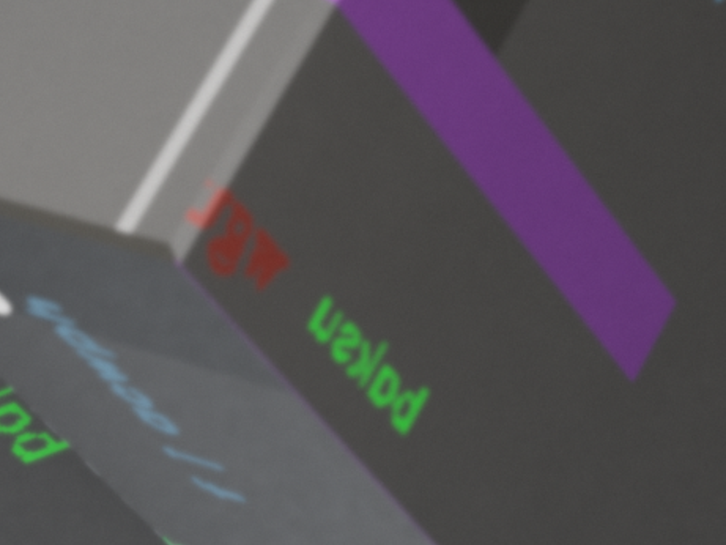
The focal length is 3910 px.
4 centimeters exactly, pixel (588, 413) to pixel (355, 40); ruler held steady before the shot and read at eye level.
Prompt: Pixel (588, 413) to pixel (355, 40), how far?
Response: 4 centimeters.

